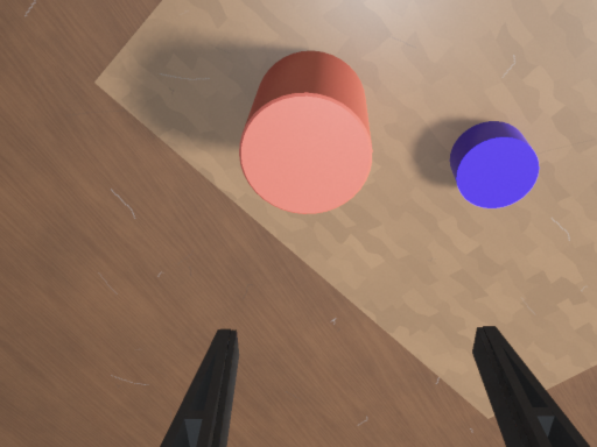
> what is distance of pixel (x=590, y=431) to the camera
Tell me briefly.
42.2 cm, roughly.
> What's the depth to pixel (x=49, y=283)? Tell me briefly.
37.4 cm.
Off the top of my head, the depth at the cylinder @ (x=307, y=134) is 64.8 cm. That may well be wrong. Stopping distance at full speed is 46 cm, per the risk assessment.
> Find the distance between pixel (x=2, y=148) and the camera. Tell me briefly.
32.1 cm or so.
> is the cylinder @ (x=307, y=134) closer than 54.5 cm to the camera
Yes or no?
yes
